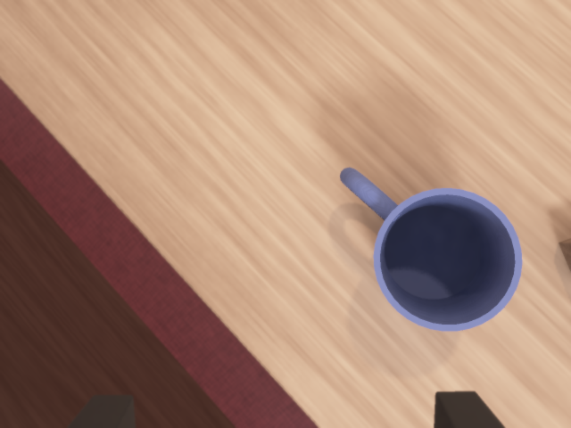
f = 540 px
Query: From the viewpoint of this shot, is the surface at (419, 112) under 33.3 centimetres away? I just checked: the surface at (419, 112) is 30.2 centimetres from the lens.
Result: Yes
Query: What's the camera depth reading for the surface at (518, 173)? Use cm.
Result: 29.1 centimetres
